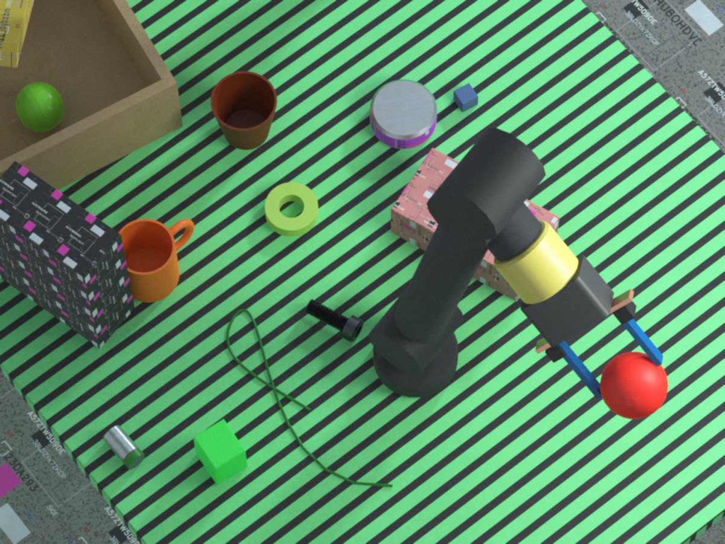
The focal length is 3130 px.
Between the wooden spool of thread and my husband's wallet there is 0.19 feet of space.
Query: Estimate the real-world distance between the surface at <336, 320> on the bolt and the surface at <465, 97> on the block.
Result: Approximately 1.1 feet
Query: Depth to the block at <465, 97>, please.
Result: Approximately 13 feet
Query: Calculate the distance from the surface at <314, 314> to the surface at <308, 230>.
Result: Approximately 0.4 feet
